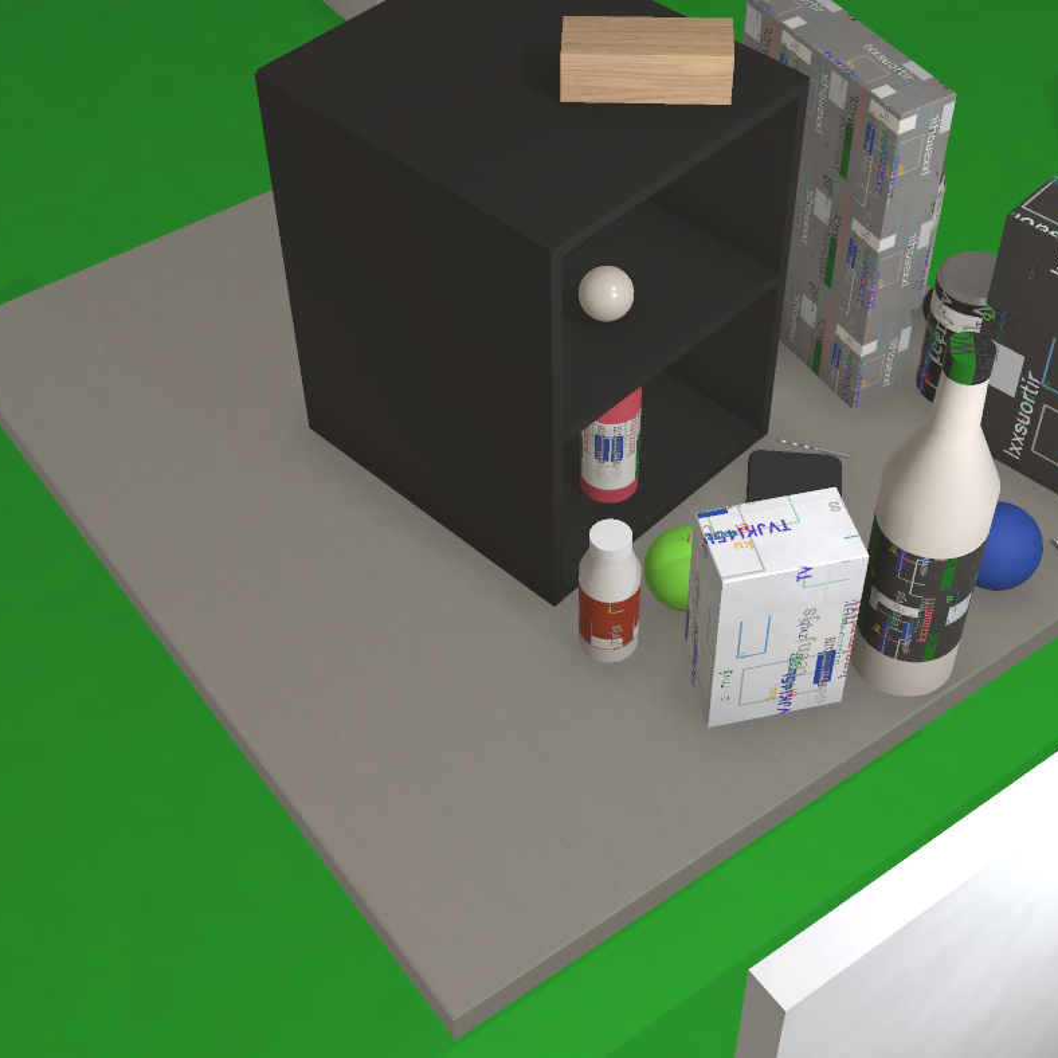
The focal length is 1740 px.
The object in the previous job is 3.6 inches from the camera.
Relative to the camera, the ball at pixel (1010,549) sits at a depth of 50 inches.
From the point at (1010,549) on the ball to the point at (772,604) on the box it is 9 inches.
